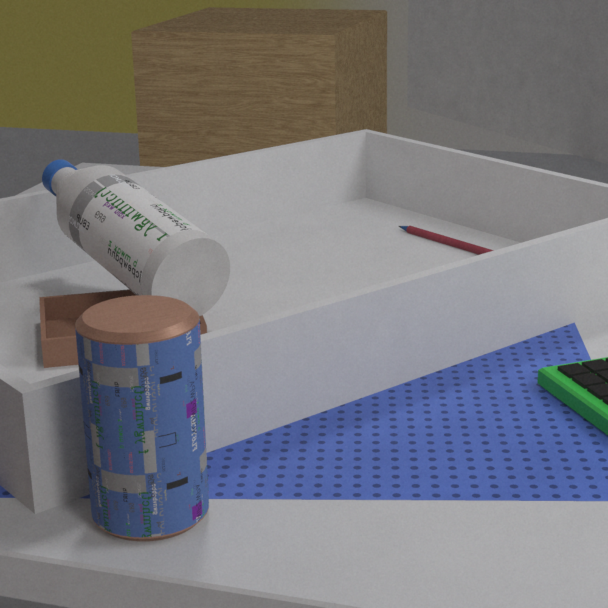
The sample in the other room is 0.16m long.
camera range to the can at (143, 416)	0.65m
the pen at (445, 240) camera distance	1.17m
